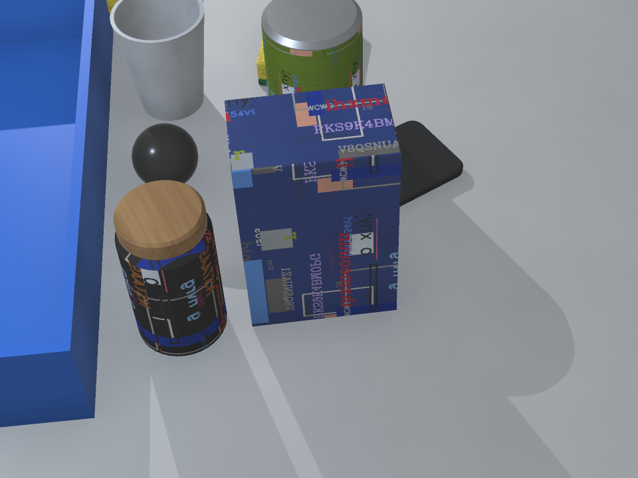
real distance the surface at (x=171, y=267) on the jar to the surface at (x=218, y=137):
235 millimeters.
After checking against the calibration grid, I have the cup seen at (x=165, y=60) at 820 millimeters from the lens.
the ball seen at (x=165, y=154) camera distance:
789 millimeters.
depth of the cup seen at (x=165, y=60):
820 millimeters.
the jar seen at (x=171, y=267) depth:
648 millimeters.
